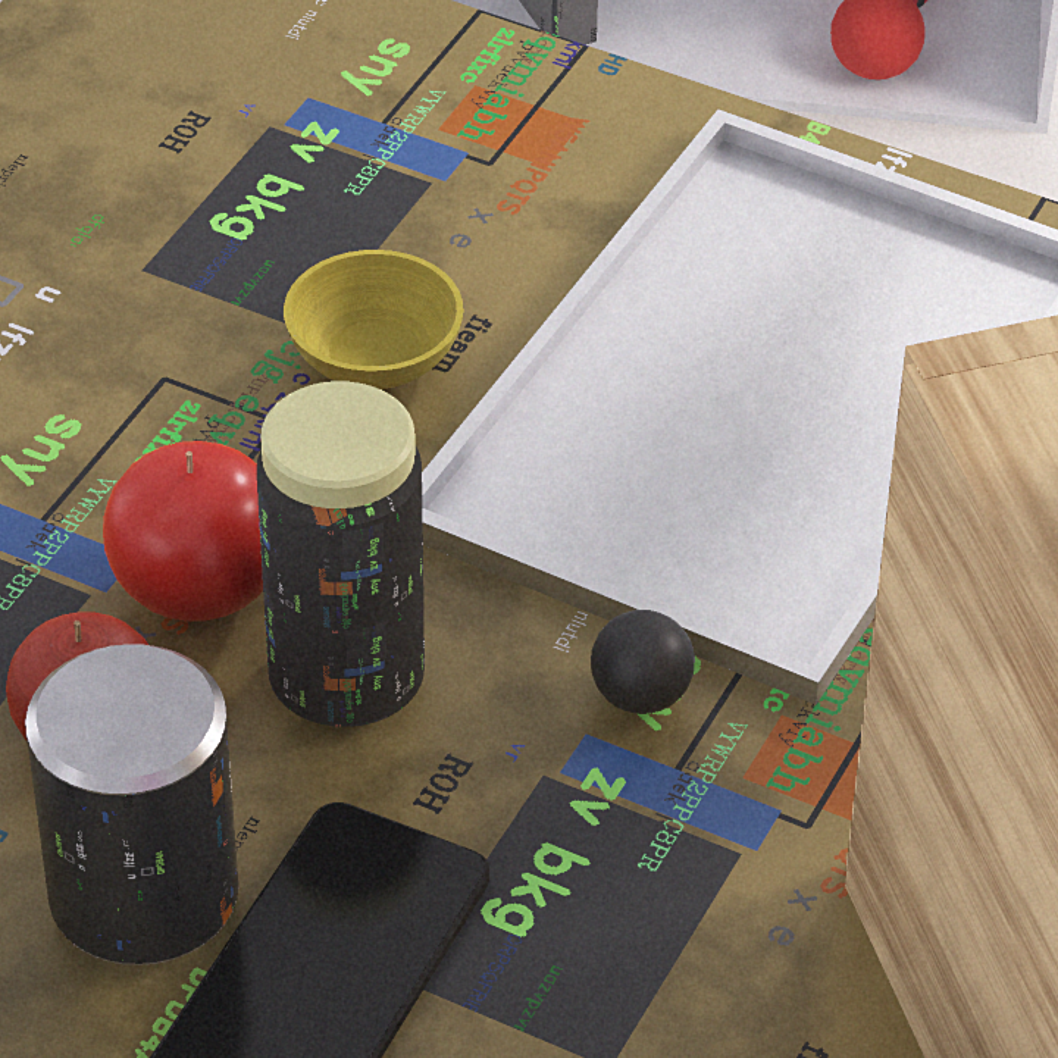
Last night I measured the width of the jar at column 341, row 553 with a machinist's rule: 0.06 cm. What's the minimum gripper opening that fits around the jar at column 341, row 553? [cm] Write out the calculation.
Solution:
0.06 cm can't be right, so I'll go by the picture.
Depth ~ 145.4 cm
Edges: (261, 556), (421, 551)
Size in the image = sqrt((421 - 261)**2 + (556 - 551)**2) = 160 px
Focal length ~ 3690 px
True size = depth * size in the image / focal length = 145.4 * 160 / 3690 = 6.3 cm
